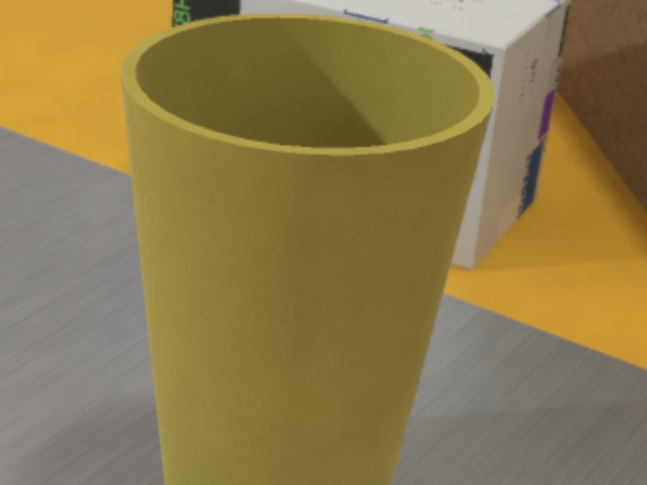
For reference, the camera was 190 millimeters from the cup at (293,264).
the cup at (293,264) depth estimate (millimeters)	190
